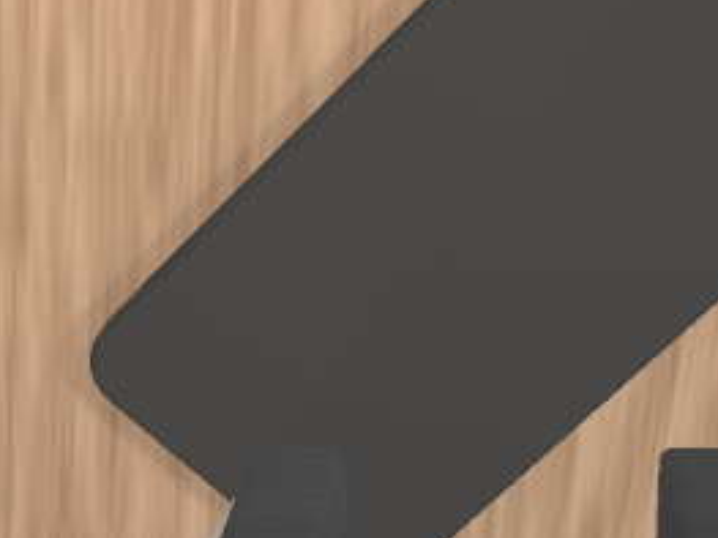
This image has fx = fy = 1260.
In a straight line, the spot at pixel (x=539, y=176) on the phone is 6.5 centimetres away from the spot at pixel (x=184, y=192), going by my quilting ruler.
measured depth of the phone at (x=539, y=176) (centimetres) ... 21.7
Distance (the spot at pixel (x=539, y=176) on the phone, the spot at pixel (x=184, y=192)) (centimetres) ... 6.5
